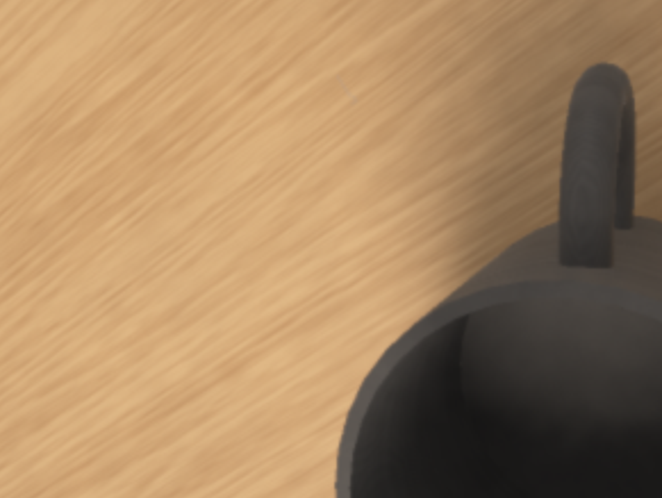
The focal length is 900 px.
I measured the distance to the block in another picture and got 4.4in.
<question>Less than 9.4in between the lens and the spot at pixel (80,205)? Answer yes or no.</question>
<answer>No</answer>
